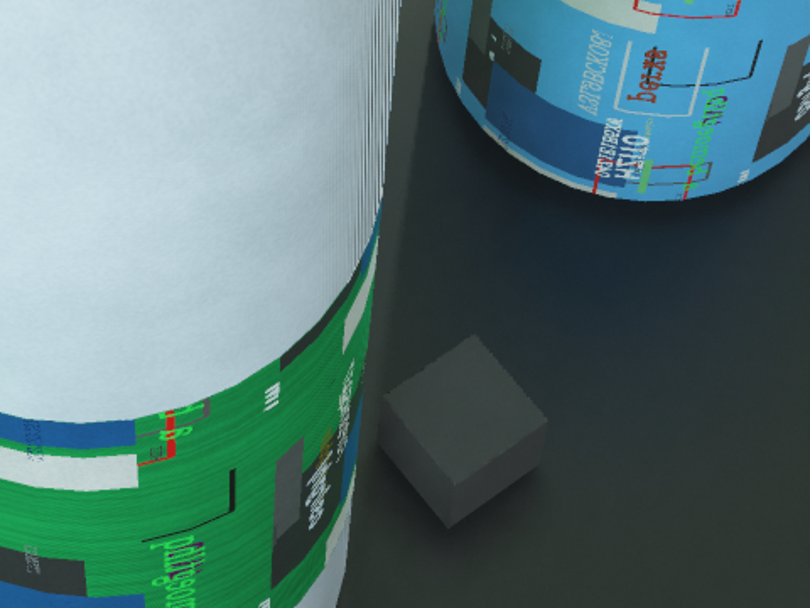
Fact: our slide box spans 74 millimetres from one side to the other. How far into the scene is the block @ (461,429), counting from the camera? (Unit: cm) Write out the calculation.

Physical span ≈ 2.8 cm
Endpoints: (405, 474), (517, 385)
Span in pixels = √((517 − 405)² + (474 − 385)²) = 143 px
Focal length ≈ 3260 px
Depth = focal length × physical span ÷ span in pixels = 3260 × 2.8 ÷ 143 = 63.8 cm
